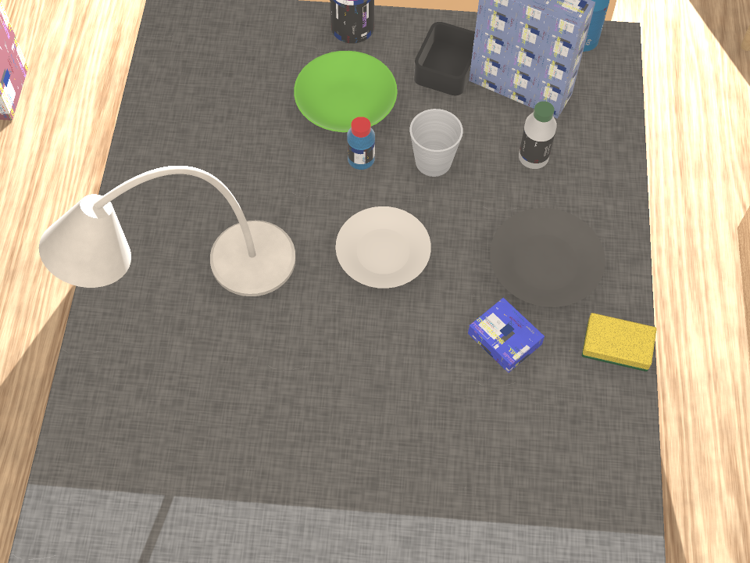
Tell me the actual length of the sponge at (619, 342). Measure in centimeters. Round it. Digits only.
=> 10
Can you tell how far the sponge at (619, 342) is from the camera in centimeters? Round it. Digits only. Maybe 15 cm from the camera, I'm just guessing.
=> 158
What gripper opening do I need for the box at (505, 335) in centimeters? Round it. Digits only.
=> 9
